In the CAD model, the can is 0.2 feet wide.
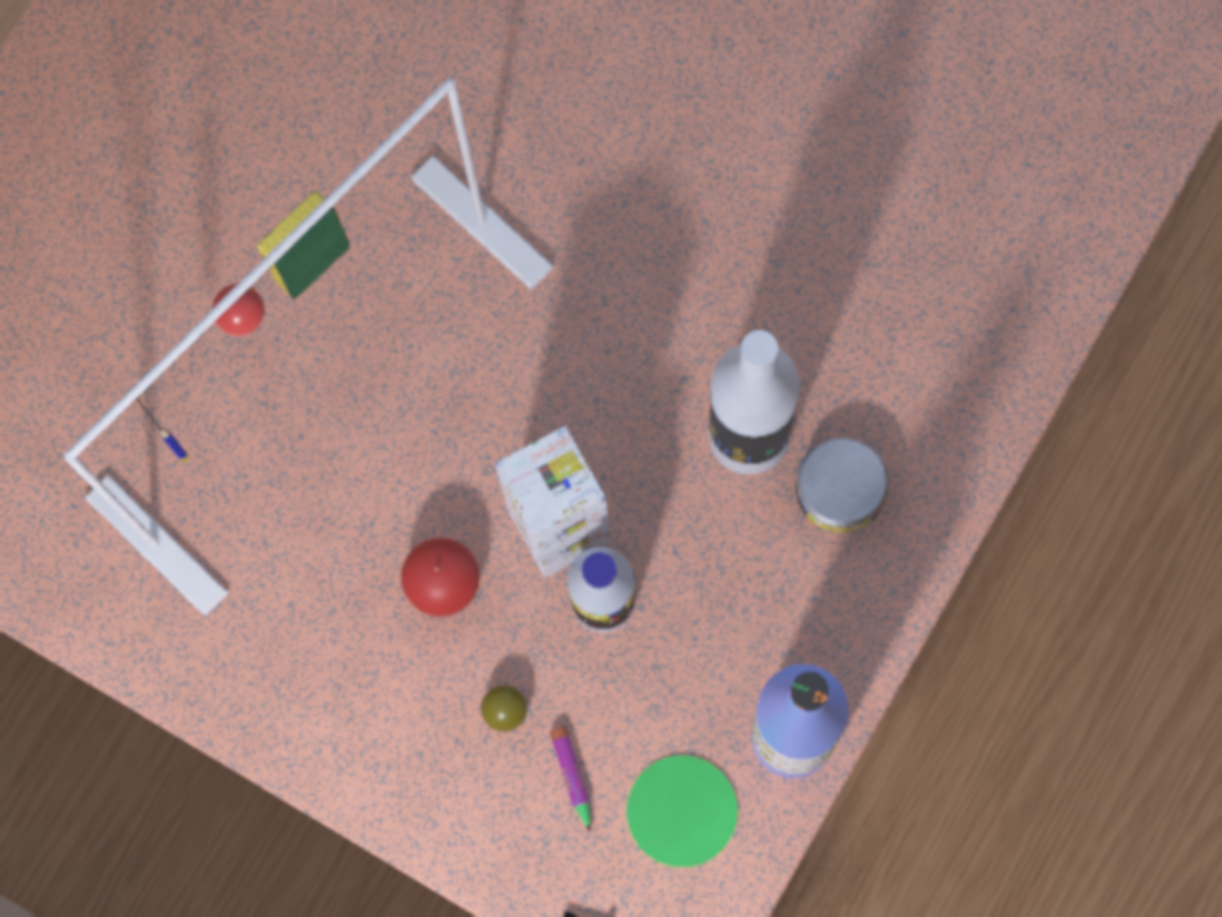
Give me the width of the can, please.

0.2 feet

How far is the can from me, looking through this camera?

5.8 feet

